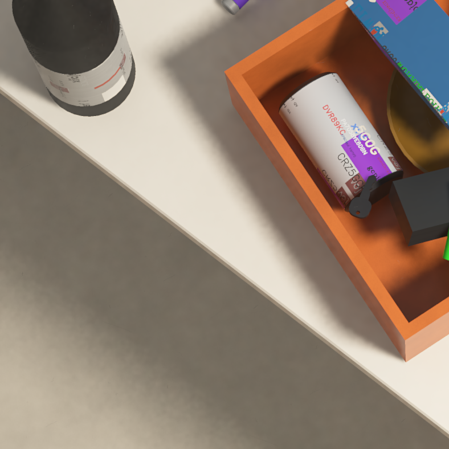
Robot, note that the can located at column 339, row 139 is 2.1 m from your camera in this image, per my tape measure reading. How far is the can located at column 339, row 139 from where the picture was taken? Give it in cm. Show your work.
Distance ≈ 210.0 cm, as given
There's nothing to calculate: the depth is 210.0 cm.
